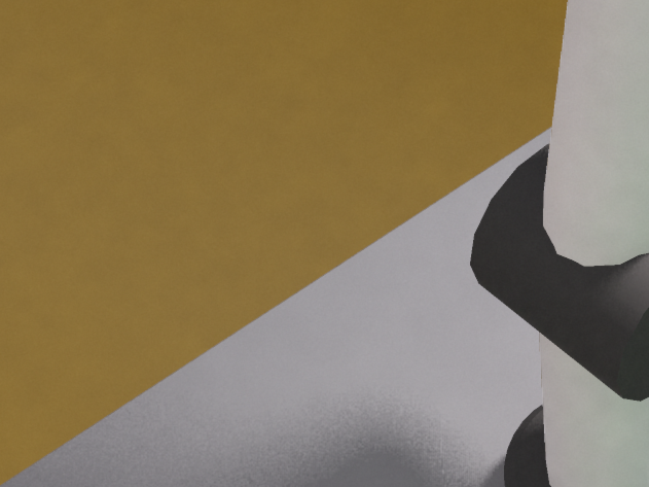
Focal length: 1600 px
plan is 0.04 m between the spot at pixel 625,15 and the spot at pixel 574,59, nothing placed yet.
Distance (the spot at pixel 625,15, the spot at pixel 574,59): 0.03 m.
